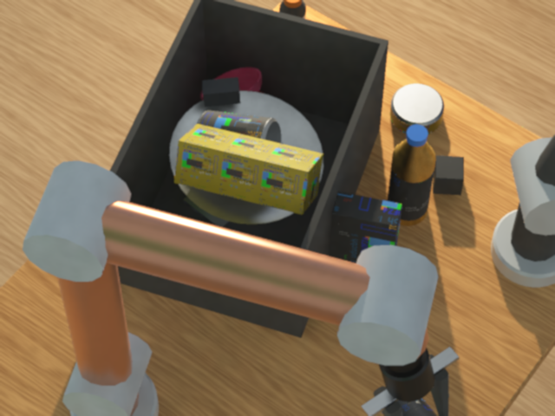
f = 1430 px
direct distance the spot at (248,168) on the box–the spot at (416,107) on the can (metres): 0.41
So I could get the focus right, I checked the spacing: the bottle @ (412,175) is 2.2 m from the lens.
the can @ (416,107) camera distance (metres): 2.41
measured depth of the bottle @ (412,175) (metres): 2.2
